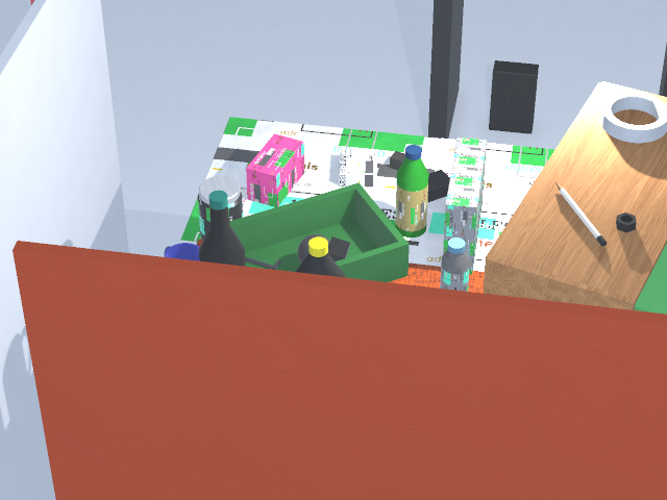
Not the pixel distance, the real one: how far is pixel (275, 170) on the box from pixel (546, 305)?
around 3.6 feet
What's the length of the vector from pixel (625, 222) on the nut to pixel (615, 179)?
around 0.4 feet
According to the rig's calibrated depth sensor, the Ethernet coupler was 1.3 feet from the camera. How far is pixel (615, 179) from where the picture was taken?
around 7.6 feet
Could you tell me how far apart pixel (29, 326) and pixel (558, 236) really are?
around 2.4 feet
